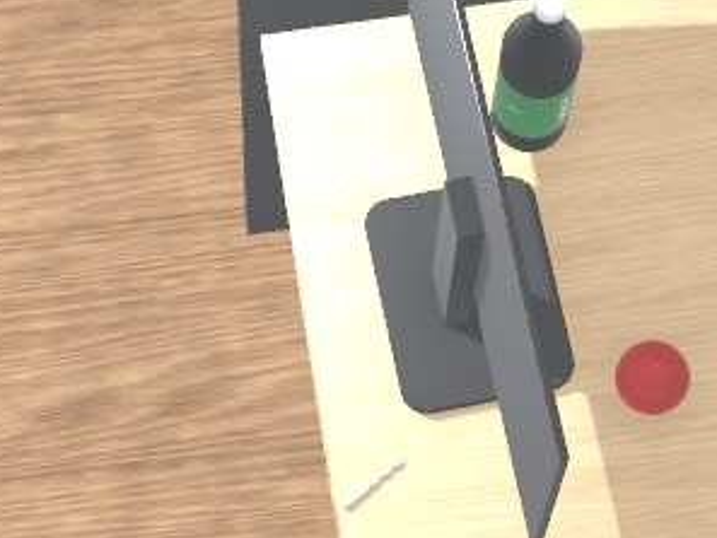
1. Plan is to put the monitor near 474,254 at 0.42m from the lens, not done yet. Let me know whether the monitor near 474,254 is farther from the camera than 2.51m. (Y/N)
Y
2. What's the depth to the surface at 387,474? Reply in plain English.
3.21m or so.
